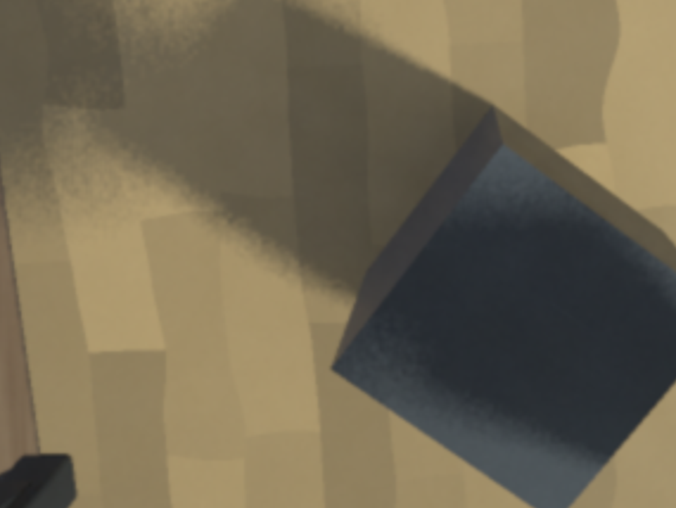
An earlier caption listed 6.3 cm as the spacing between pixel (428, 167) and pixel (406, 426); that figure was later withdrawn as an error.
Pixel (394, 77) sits 13.3 cm from the camera.
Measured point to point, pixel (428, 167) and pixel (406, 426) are 4.9 cm apart.
